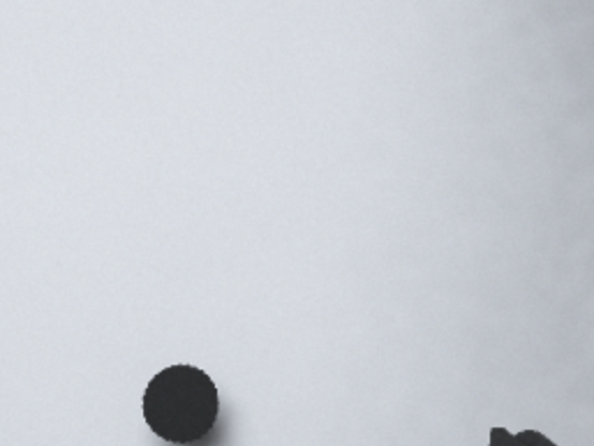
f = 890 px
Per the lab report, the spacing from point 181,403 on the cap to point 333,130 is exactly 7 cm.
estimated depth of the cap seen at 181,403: 18 cm
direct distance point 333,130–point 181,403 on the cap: 7 cm
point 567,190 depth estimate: 21 cm
